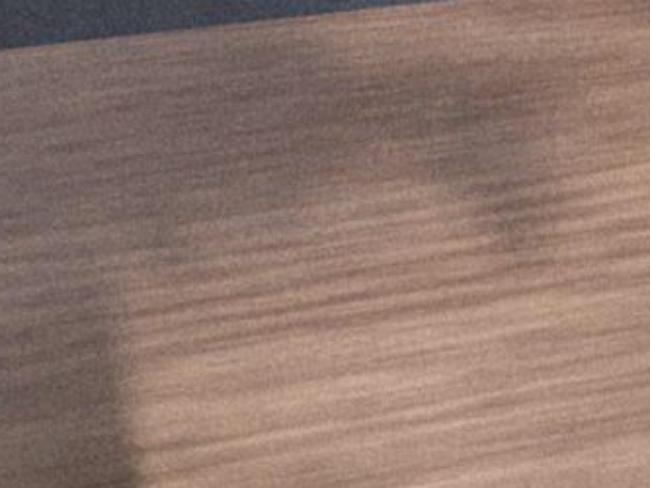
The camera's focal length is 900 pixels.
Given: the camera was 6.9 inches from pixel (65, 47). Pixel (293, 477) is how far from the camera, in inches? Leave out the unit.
6.1
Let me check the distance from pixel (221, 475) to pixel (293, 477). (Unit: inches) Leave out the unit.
0.5
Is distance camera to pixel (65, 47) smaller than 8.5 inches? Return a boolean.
true
